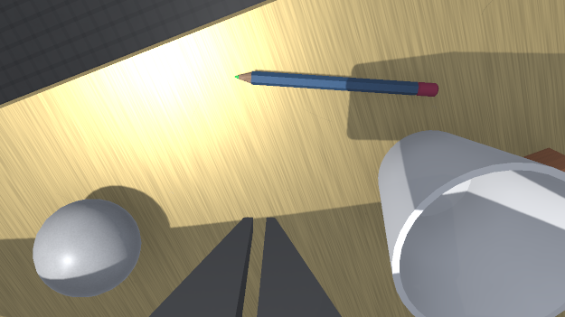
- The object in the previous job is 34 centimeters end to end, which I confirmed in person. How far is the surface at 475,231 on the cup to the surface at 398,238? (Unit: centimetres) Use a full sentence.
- The Euclidean distance from the surface at 475,231 on the cup to the surface at 398,238 measures 8.9 centimetres.
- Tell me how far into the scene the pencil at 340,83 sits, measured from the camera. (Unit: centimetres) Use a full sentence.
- The pencil at 340,83 is at a depth of 20.5 centimetres.
